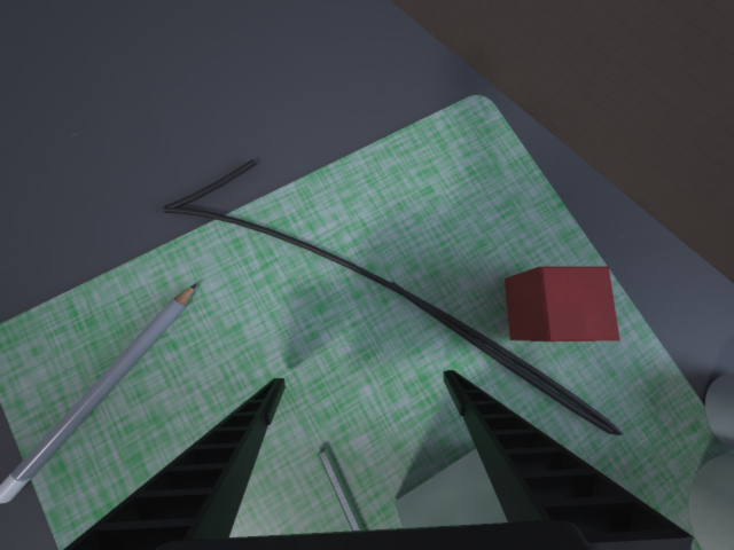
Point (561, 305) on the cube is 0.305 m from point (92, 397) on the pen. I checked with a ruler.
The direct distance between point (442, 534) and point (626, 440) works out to 0.241 m.
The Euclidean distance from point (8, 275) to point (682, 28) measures 0.76 m.
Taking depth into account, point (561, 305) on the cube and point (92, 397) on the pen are 0.305 m apart.
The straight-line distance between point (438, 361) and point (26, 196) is 0.331 m.
